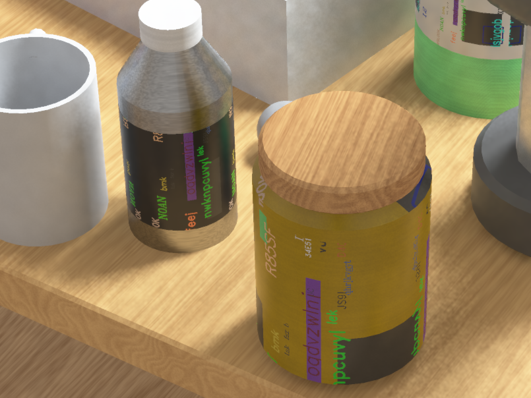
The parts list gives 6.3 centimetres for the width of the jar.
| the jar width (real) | 6.3 centimetres. |
